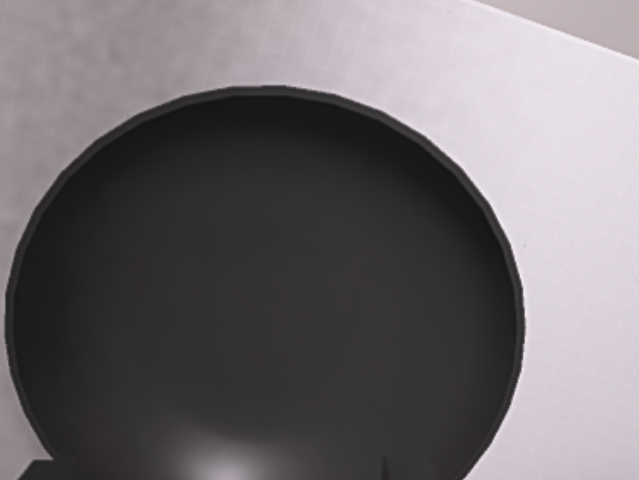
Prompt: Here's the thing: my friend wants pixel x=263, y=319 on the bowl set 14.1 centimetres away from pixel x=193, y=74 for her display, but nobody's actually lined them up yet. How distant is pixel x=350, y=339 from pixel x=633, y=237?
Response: 12.3 centimetres

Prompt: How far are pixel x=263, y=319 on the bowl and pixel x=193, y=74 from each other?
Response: 10.2 centimetres

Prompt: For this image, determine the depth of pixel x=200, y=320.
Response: 24.9 centimetres

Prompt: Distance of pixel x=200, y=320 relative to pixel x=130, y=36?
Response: 11.6 centimetres

